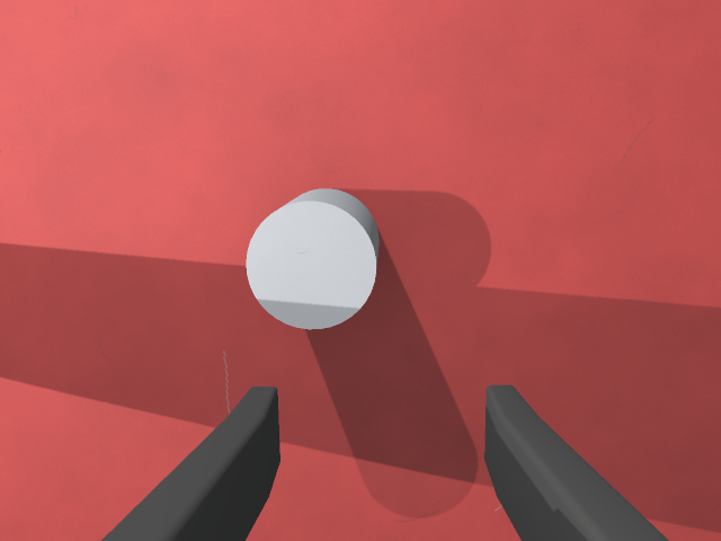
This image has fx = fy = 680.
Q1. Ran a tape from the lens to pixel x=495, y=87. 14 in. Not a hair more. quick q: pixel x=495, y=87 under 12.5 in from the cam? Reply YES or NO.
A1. NO

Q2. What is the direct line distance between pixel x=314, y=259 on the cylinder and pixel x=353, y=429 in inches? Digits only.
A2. 5.4

